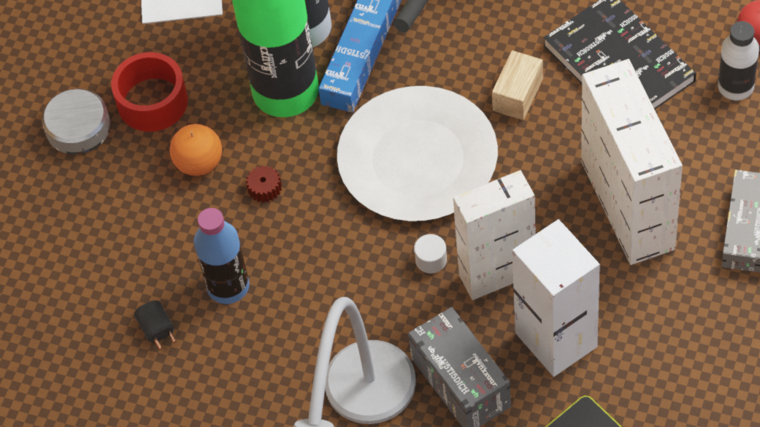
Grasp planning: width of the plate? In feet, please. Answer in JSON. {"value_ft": 0.7}
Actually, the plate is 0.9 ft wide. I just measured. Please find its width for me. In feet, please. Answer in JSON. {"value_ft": 0.9}
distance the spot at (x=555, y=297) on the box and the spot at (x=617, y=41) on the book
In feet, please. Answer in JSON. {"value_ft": 2.3}
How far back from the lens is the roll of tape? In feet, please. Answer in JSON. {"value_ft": 13}
